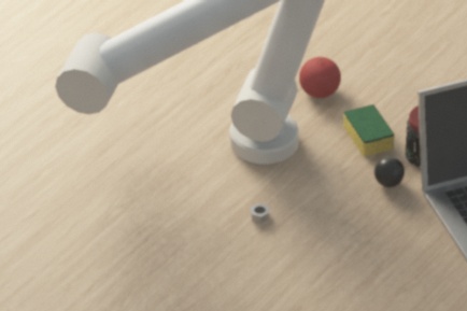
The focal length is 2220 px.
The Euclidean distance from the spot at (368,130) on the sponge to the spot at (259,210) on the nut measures 0.28 m.
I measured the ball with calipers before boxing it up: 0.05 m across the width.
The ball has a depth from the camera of 3.82 m.
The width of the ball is 0.05 m.
